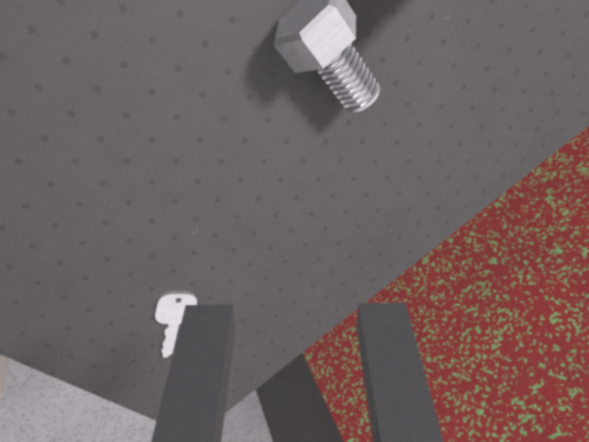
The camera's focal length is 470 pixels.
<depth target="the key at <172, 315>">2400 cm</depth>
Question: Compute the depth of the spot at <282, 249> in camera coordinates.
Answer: 28.6 cm

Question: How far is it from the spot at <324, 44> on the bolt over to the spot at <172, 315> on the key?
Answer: 17.6 cm

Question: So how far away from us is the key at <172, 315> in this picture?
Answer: 2400 cm can't be right. It looks like about 28.1 cm.

